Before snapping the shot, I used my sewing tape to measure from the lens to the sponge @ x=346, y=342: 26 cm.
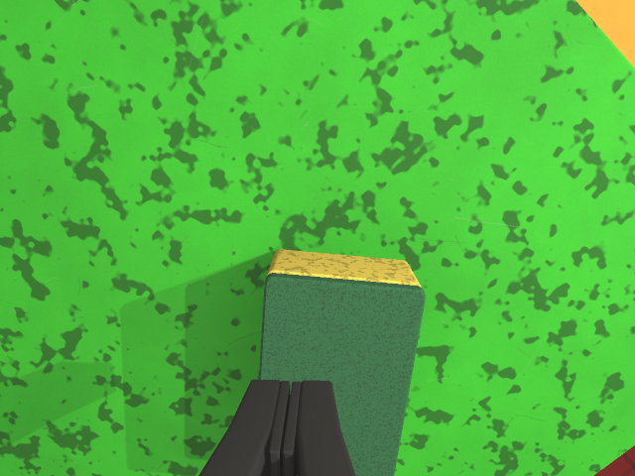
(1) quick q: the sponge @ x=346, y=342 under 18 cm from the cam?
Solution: nope
